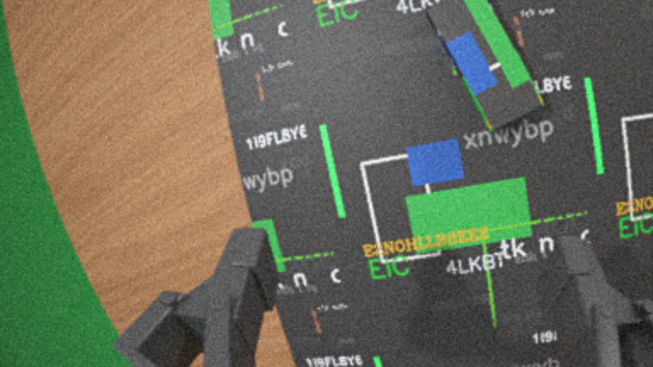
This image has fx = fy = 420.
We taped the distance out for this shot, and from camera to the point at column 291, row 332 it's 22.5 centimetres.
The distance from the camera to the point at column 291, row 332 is 22.5 centimetres.
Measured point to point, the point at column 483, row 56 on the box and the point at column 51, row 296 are 159.3 centimetres apart.
